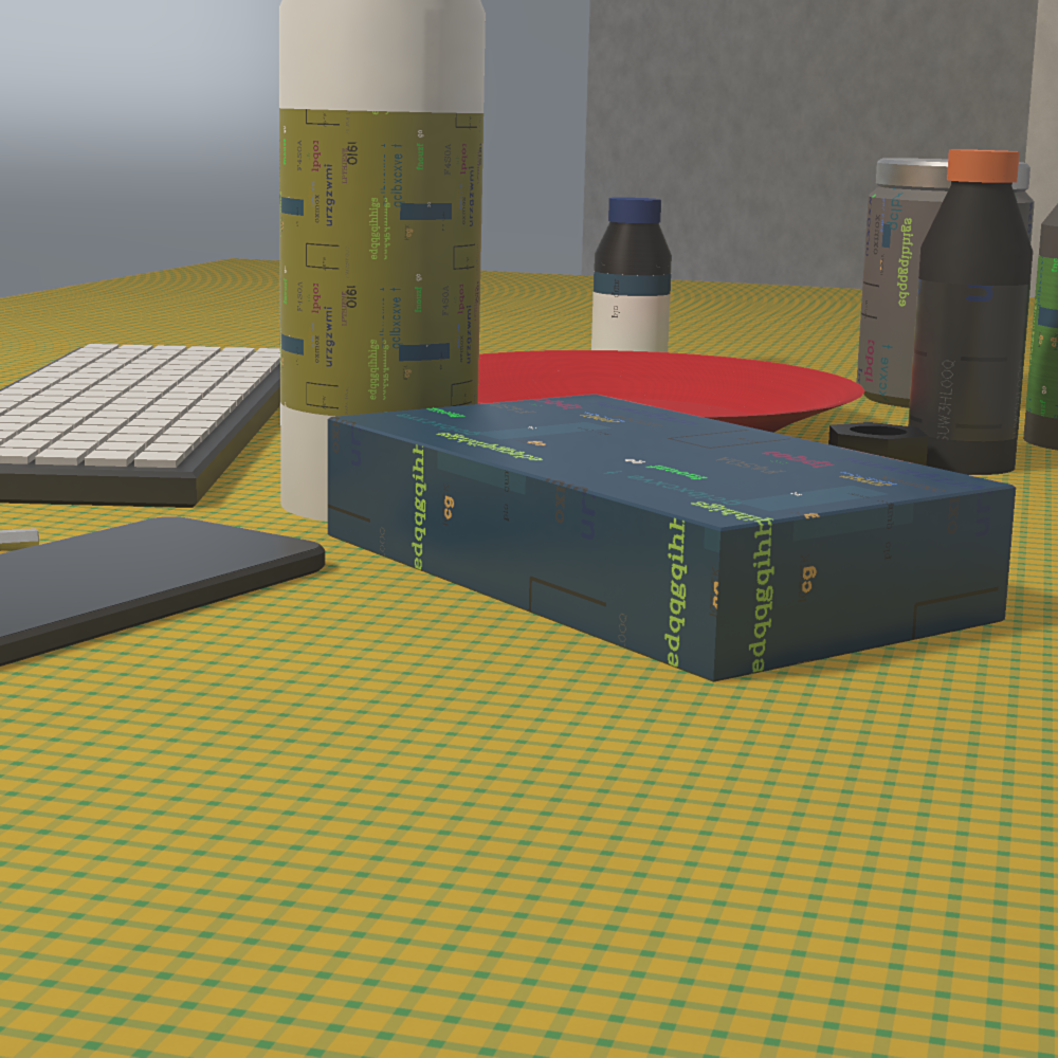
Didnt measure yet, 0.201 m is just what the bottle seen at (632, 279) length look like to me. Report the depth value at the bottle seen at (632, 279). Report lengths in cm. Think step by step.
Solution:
Physical size ≈ 8.6 cm
Opposite edges: (629, 351), (635, 198)
Size in pixels = √((635 - 629)² + (351 - 198)²) = 153 px
Focal length ≈ 1890 px
Distance = focal length × physical size / size in pixels = 1890 × 8.6 / 153 = 106.2 cm
